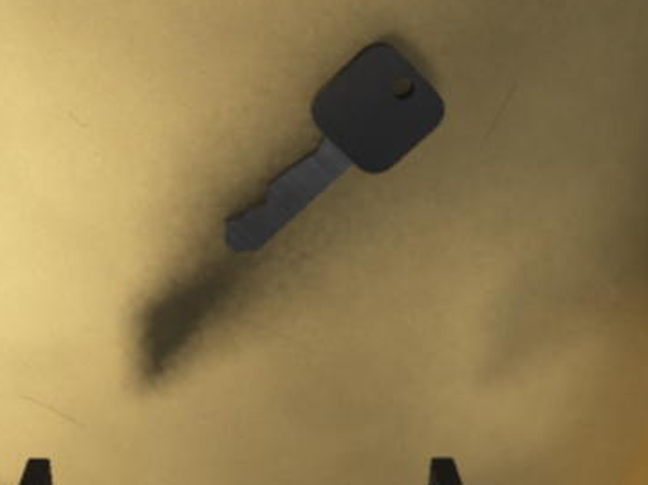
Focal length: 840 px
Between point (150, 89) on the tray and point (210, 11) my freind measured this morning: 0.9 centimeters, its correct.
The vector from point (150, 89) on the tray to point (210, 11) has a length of 0.9 centimeters.
